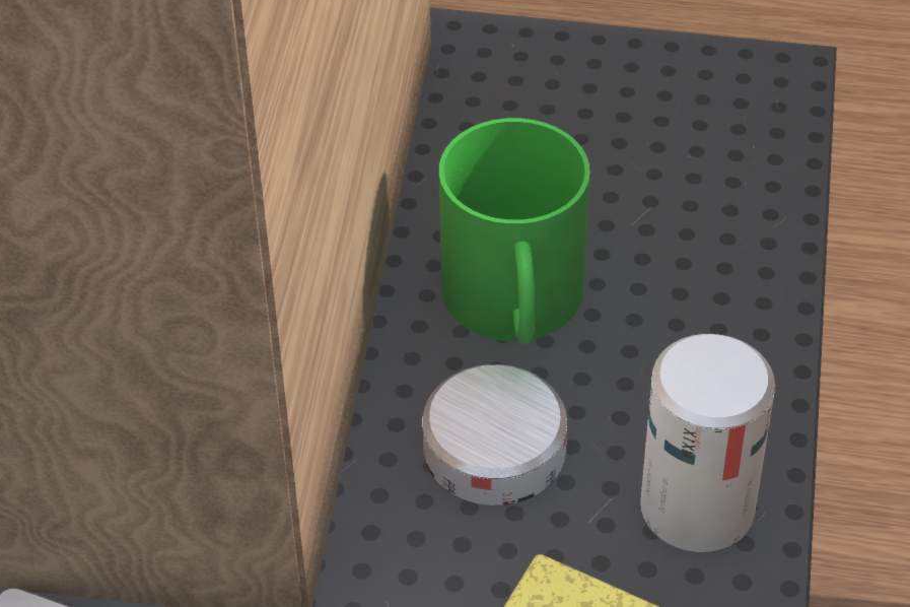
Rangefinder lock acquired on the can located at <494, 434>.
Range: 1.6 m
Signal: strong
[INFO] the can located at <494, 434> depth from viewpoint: 1.6 m
